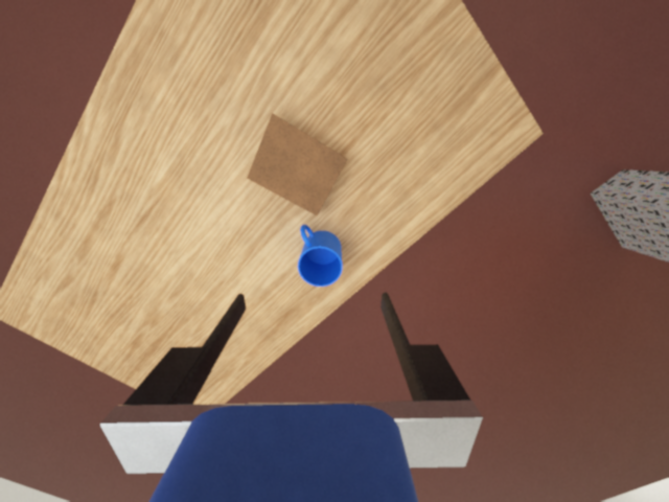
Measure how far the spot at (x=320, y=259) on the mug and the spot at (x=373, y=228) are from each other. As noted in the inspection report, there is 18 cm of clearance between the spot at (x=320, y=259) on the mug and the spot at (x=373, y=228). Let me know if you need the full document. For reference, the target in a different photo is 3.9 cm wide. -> You said it's 18 cm.
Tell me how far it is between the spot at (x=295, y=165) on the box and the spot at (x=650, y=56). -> 214.1 cm
